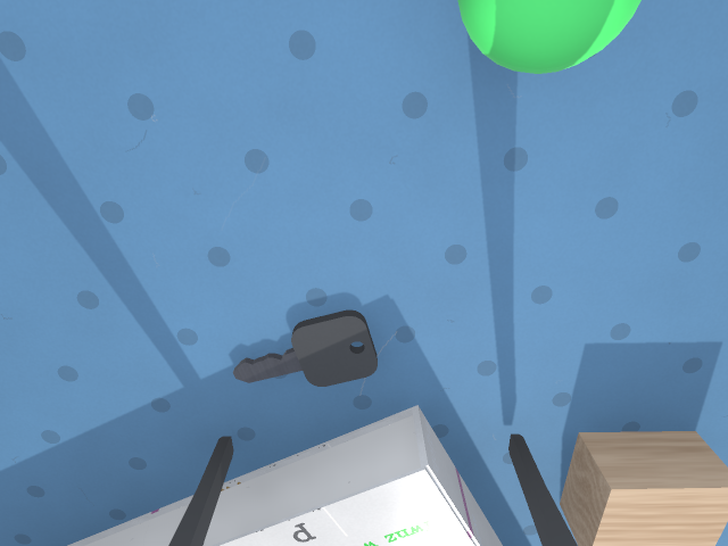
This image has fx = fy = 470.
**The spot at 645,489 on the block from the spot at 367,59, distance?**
Just about 5.2 inches.

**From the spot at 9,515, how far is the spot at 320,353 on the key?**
The distance is about 5 inches.

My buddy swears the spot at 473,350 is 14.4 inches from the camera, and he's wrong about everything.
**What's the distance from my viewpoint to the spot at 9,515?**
The depth is 6.2 inches.

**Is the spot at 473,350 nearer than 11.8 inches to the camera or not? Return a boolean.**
True

